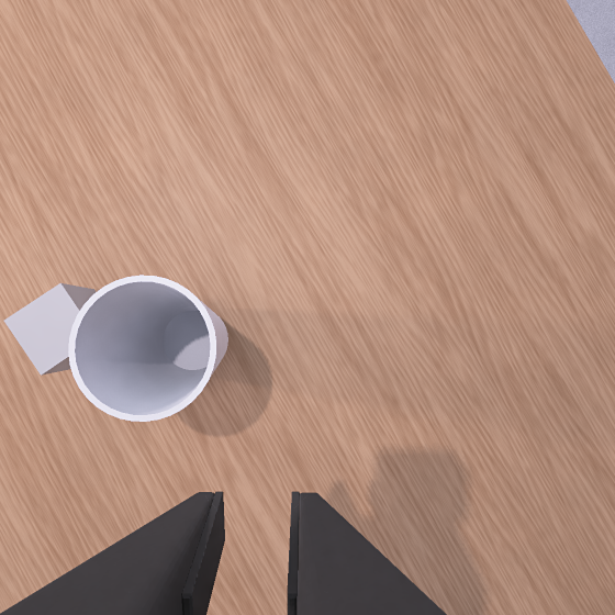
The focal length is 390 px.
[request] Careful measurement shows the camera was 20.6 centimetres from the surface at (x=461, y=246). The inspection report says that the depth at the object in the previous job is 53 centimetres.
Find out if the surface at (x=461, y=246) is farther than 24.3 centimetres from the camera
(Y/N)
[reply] N
